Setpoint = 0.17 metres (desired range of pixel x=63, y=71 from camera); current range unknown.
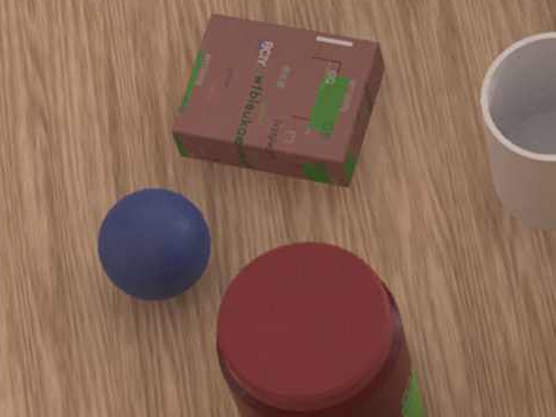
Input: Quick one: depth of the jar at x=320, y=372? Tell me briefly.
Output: Around 1.056 metres.
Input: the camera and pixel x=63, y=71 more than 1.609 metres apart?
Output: No.
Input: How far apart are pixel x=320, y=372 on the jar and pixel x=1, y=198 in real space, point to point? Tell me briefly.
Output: roughly 0.286 metres
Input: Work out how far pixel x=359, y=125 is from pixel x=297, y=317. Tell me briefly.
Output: I get 0.201 metres.
